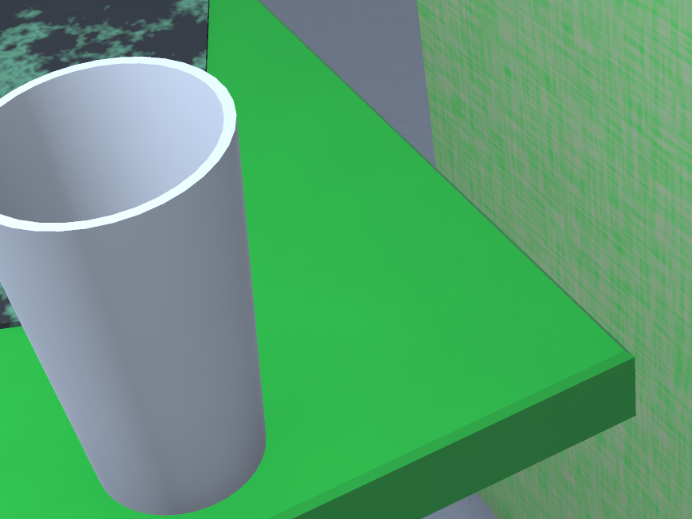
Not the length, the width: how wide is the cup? 61mm or so.
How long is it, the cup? That's around 121mm.
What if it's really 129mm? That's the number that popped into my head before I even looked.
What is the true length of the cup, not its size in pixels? Around 121mm, longest side.
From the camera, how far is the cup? About 370mm from the camera.
